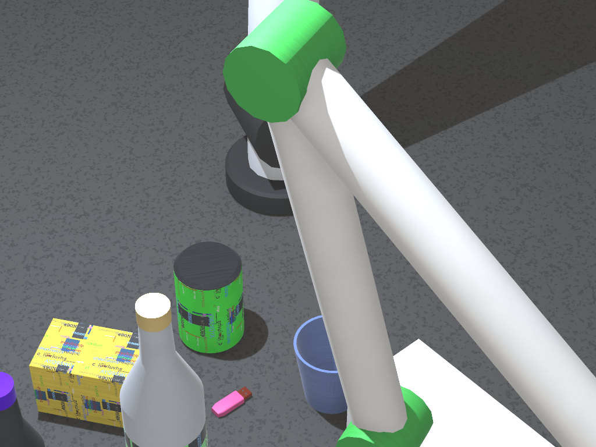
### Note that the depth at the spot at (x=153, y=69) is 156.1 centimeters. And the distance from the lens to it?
The stated value is 156.1 centimeters.

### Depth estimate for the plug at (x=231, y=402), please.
118.1 centimeters from the camera.

